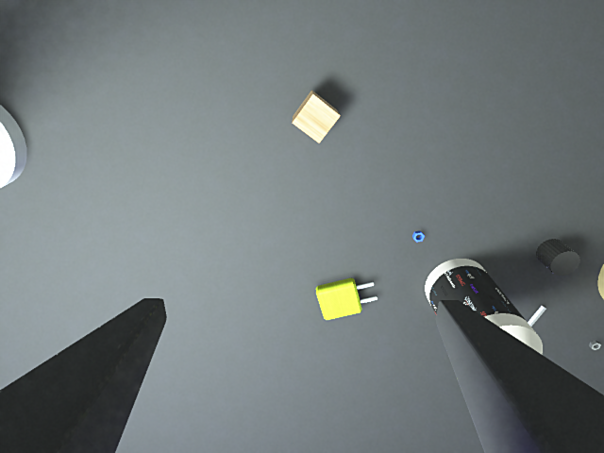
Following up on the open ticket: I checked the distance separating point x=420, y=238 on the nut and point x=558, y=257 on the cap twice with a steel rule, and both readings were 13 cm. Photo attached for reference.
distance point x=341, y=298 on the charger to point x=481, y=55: 26 cm.
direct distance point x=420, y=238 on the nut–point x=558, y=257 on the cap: 13 cm.
